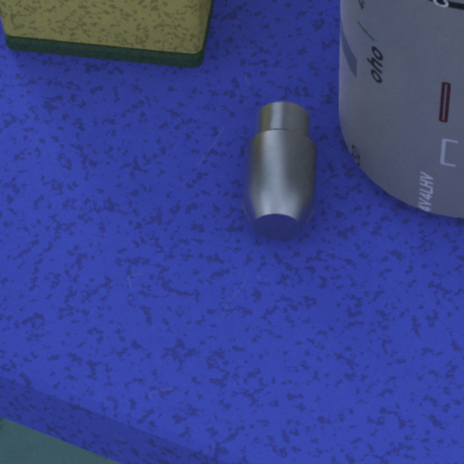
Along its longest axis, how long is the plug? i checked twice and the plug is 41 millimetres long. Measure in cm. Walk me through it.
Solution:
True size ≈ 4.1 cm (as stated)
No estimate is needed, so the answer is 4.1 cm.
